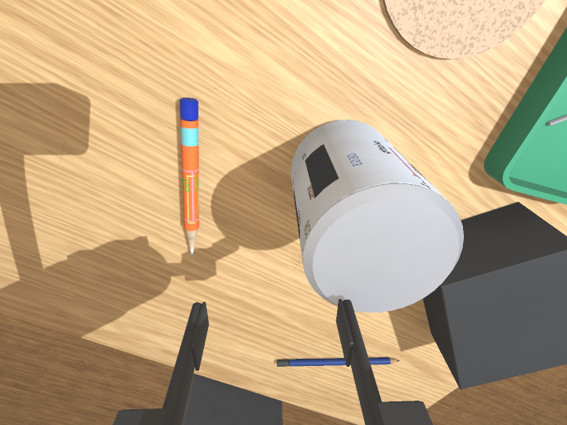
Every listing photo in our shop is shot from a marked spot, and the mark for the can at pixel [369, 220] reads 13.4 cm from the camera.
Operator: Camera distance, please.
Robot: 13.4 cm from the camera.
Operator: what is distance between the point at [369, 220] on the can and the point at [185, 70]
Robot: 15.2 cm
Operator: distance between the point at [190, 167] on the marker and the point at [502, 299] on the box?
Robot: Straight line: 24.2 cm.
